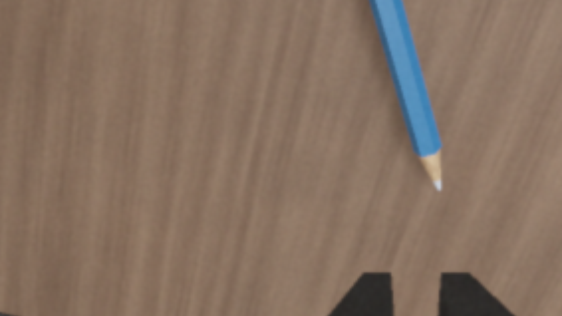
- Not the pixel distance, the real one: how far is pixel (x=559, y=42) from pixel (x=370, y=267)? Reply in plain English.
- Approximately 8.2 cm.
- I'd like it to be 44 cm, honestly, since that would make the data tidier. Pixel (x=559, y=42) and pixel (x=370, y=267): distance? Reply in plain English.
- approx 8.2 cm
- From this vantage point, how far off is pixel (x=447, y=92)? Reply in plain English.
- Close to 19.2 cm.
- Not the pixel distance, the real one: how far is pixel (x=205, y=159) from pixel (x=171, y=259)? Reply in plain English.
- My estimate is 3.6 cm.
